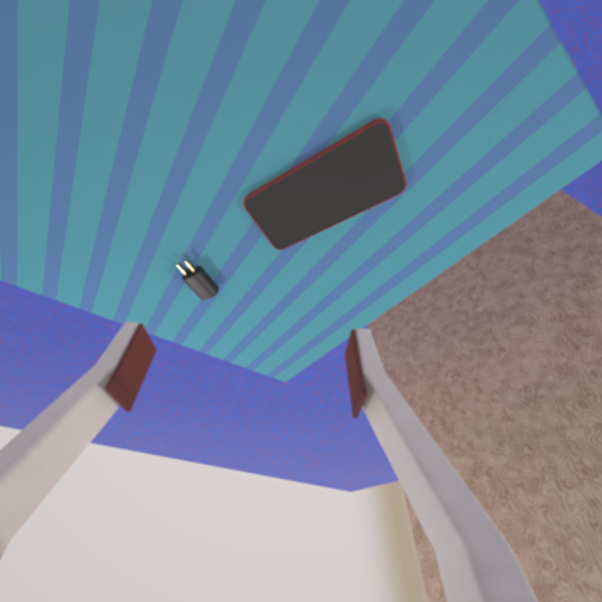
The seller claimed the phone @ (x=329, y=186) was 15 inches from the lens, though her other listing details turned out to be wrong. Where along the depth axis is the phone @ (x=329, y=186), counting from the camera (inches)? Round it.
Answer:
about 11 inches
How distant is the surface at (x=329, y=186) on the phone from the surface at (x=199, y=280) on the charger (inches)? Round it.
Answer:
about 7 inches
